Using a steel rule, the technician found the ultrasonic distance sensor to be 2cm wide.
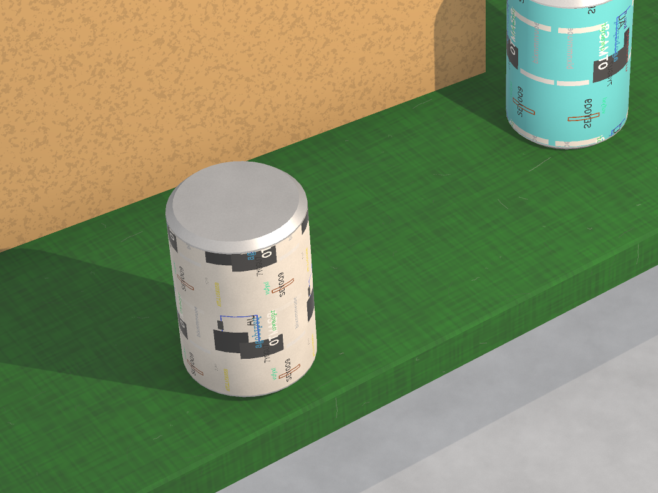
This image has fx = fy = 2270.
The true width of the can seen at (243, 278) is 7.2cm.
